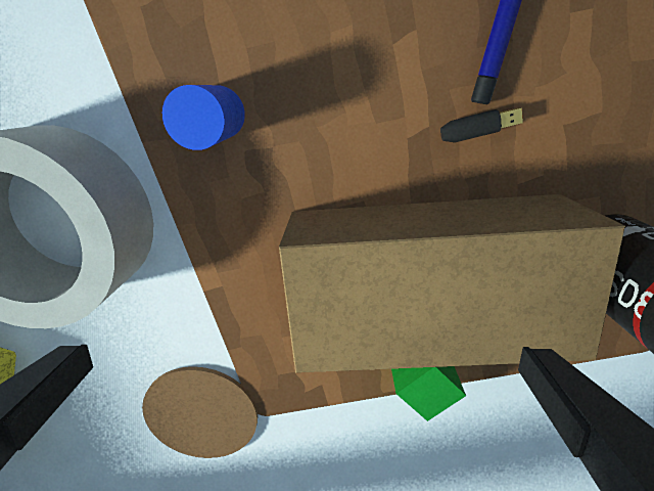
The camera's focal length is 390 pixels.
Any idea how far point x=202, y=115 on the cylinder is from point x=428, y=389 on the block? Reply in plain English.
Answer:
Roughly 8.3 in.
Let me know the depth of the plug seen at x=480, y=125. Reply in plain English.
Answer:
Somewhere near 8.4 in.
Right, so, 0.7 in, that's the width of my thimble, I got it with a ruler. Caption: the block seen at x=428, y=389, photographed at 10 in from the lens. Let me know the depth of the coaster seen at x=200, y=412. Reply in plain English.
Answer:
That's 12 in.
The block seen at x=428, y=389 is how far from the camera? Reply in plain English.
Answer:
10 in from the camera.
